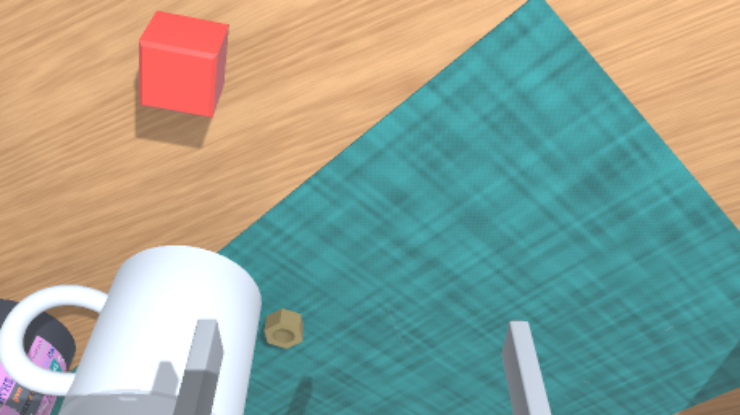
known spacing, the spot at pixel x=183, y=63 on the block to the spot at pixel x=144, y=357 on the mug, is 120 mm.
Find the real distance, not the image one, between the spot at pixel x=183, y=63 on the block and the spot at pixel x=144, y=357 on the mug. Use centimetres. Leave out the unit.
12
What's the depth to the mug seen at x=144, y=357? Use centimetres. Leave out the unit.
25.8
